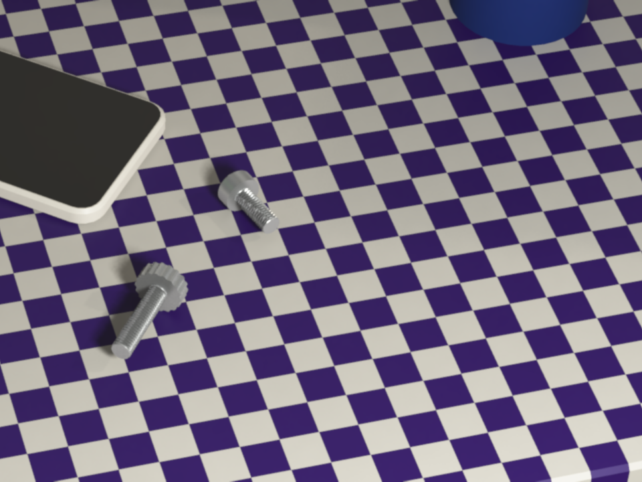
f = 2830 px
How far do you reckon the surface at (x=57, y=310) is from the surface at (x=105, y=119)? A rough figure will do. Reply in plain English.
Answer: Between the surface at (x=57, y=310) and the surface at (x=105, y=119), the distance is 4 inches.
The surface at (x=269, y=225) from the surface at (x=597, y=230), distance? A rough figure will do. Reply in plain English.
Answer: Going straight from the surface at (x=269, y=225) to the surface at (x=597, y=230) covers 5 inches.
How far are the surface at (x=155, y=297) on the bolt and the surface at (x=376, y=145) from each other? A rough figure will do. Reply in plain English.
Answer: From the surface at (x=155, y=297) on the bolt to the surface at (x=376, y=145) it is 5 inches.
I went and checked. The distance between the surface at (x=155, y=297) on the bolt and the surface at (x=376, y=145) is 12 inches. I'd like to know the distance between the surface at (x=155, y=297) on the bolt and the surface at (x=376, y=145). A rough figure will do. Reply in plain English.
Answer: Between the surface at (x=155, y=297) on the bolt and the surface at (x=376, y=145), the distance is 12 inches.
